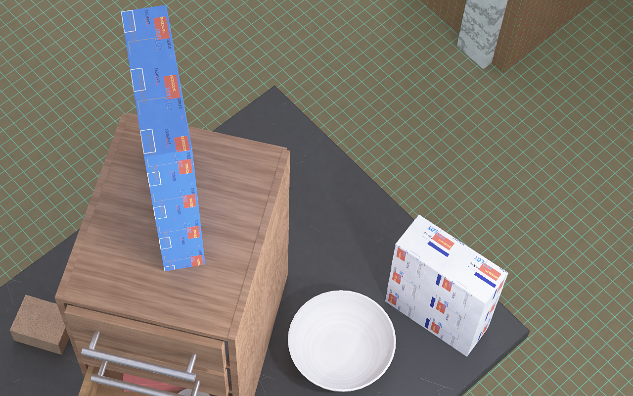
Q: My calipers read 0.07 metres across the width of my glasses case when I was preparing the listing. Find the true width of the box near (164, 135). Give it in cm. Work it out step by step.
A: Distance from the camera ≈ 144.2 cm
Endpoints: (142, 141), (188, 133)
Apparent size = √((188 − 142)² + (141 − 133)²) = 47 px
Focal length ≈ 1310 px
Actual size = distance from the camera × apparent size ÷ focal length = 144.2 × 47 ÷ 1310 = 5.2 cm
